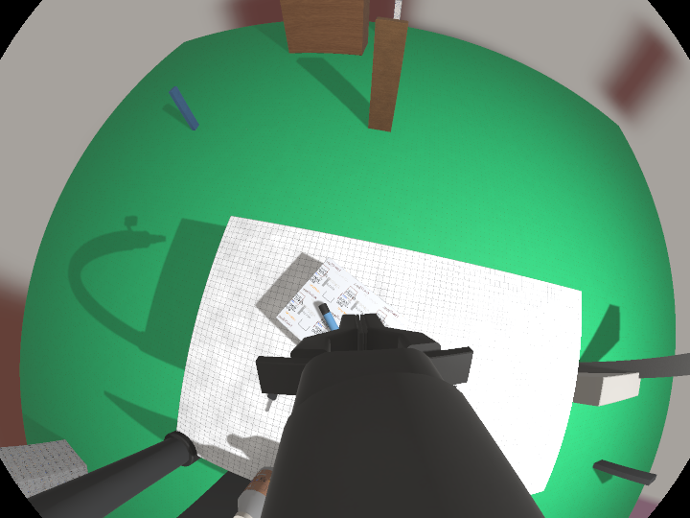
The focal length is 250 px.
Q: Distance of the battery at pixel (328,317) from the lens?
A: 39.7 centimeters.
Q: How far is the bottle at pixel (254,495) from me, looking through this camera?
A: 26 centimeters.
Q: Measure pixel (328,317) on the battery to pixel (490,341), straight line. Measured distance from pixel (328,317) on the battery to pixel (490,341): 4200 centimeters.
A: About 35.2 centimeters, going by the photo. Is 4200 centimeters a typo?
